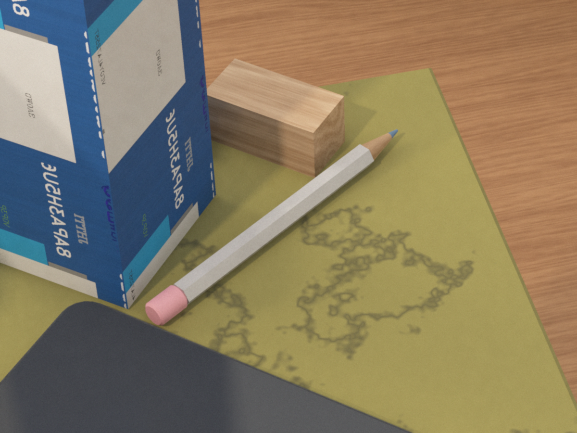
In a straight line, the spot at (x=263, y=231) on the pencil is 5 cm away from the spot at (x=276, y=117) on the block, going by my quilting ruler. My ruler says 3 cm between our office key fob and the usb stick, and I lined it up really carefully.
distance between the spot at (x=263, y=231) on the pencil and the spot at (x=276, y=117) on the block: 5 cm
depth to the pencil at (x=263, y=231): 67 cm
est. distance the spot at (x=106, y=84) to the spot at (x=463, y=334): 16 cm
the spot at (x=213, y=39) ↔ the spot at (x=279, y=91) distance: 96 cm
